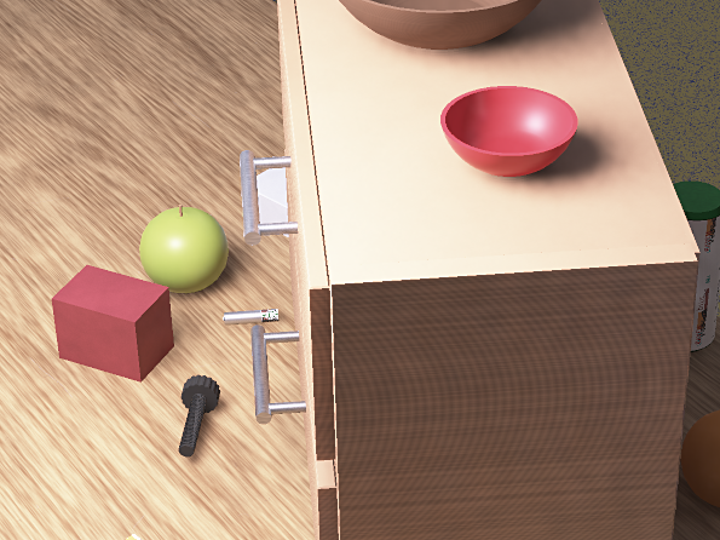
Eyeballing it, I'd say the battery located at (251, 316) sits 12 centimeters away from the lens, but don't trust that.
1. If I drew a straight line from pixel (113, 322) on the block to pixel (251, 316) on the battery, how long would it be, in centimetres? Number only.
12.8
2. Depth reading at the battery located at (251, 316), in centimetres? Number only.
158.7
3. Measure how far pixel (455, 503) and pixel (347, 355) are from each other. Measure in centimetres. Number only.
13.4
